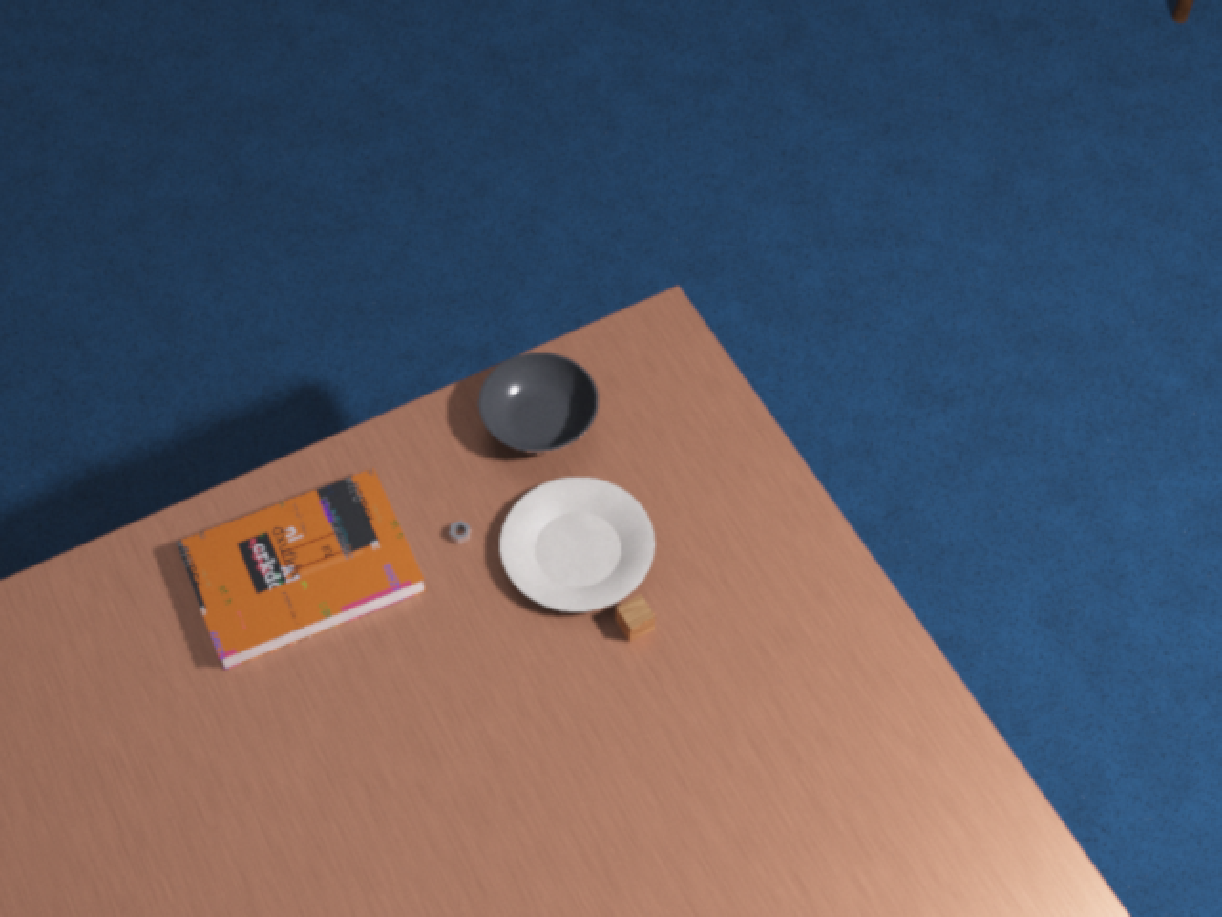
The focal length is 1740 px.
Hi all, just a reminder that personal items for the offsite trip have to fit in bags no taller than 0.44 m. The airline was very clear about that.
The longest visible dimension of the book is 0.2 m.
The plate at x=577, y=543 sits 1.8 m from the camera.
